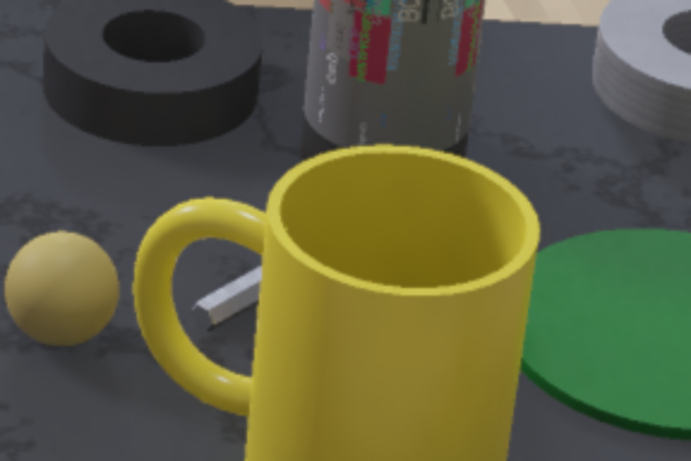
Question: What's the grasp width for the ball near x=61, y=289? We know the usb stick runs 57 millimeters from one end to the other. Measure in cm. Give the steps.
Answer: Distance ~ 89.0 cm
Endpoints: (5, 289), (118, 289)
Apparent size = 118 - 5 = 113 px
Focal length ~ 3280 px
Real size = distance * apparent size / focal length = 89.0 * 113 / 3280 = 3.1 cm
